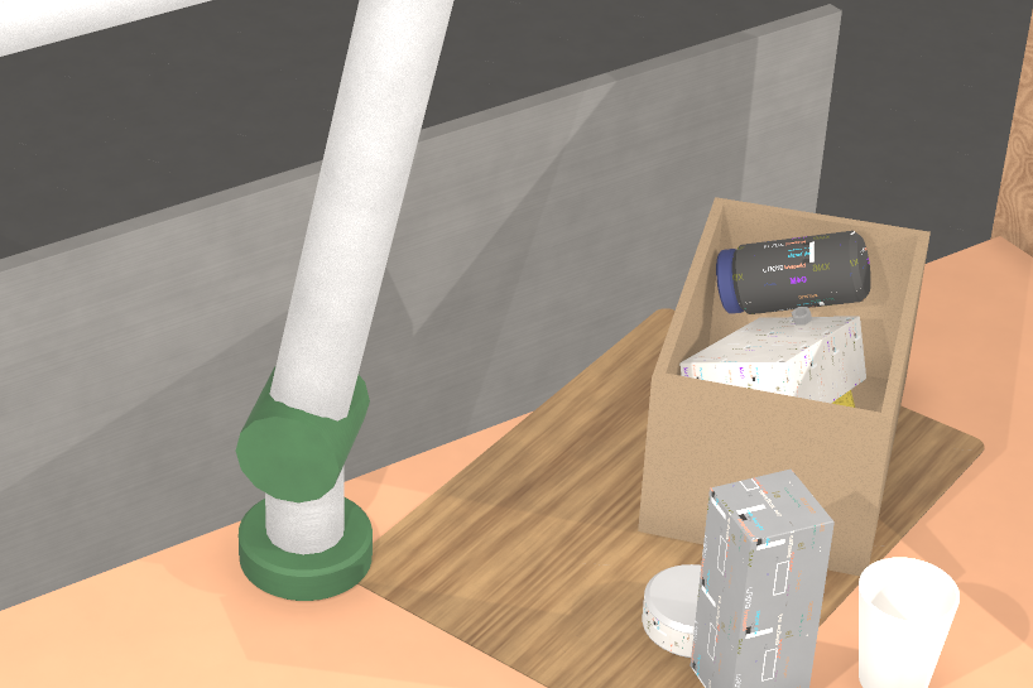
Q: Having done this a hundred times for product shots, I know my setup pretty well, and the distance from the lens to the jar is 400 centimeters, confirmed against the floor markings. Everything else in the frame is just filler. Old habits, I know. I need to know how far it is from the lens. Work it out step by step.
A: Depth = 400.0 cm (given)
Answer: 400.0 cm
